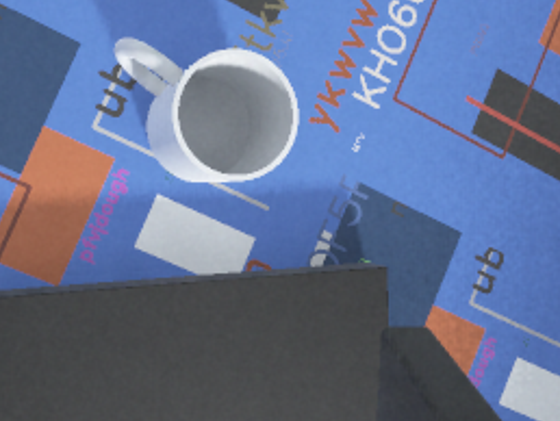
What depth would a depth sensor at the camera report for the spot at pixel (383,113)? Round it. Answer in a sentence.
Measured from the camera, the spot at pixel (383,113) is 47 cm away.
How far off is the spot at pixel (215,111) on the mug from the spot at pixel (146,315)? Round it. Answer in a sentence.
Measured in 3D, the distance from the spot at pixel (215,111) on the mug to the spot at pixel (146,315) is 13 cm.
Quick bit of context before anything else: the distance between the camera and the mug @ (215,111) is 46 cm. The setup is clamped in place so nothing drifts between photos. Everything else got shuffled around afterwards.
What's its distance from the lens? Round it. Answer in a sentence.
The mug @ (215,111) is at a depth of 46 cm.
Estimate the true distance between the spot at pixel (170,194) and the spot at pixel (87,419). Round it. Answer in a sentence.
In the real scene, the spot at pixel (170,194) and the spot at pixel (87,419) are separated by 15 cm, point to point.
